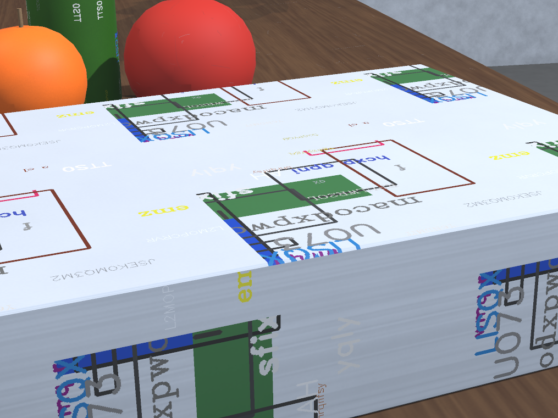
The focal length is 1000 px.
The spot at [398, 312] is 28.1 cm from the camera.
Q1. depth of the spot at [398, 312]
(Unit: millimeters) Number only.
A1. 281

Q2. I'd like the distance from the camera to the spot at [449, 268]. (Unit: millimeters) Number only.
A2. 283

